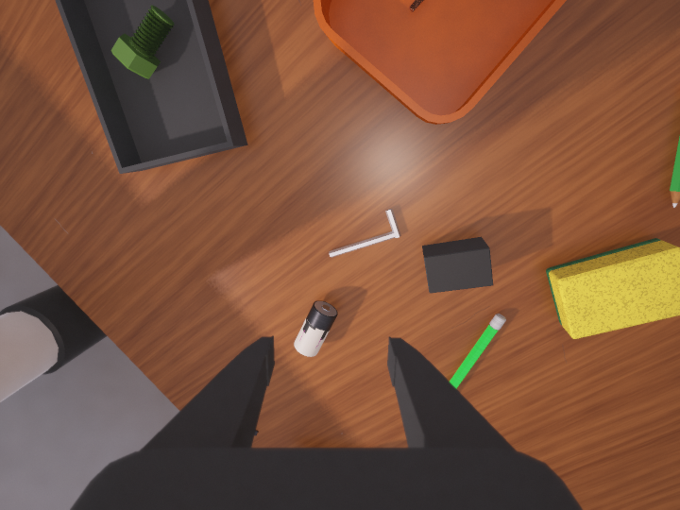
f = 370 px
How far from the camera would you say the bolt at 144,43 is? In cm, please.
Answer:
Roughly 29.9 cm from the viewpoint.
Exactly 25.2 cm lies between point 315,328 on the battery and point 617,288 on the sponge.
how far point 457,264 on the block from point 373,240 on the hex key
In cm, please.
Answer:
It comes to 7.7 cm.
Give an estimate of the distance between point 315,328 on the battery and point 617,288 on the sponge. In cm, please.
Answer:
25.2 cm, going by the figure you gave.
